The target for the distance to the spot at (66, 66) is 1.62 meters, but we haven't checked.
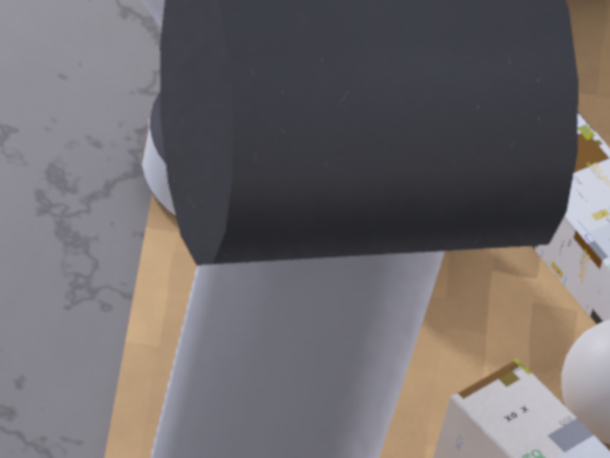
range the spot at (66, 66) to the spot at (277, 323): 0.67 meters
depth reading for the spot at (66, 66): 1.98 meters
